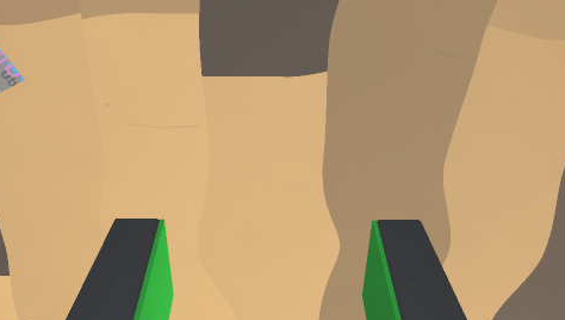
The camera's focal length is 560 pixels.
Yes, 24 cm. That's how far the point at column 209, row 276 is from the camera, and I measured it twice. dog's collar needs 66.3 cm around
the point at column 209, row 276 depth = 24 cm
